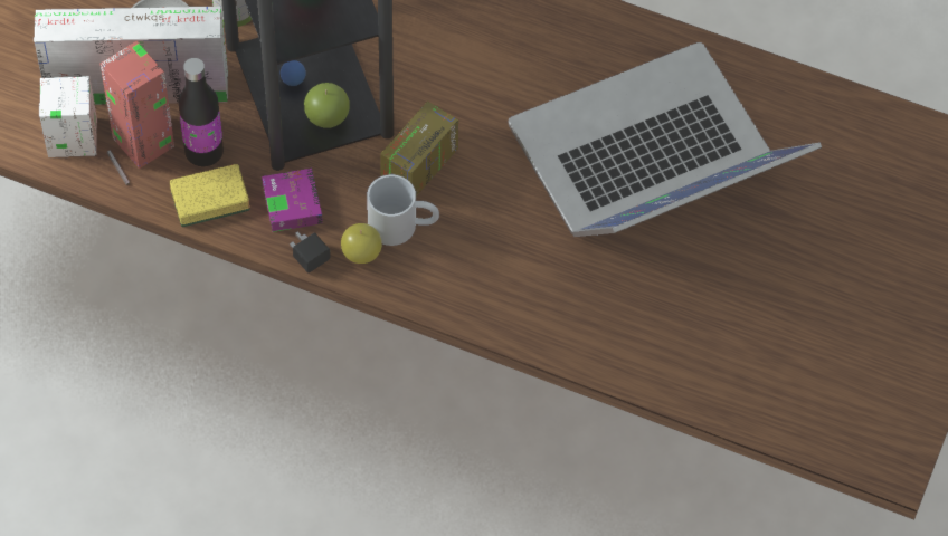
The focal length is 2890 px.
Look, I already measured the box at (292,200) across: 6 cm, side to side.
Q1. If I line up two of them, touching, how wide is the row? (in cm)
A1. It works out to 12 cm.

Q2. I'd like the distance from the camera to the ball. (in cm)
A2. The camera is 352 cm from the ball.

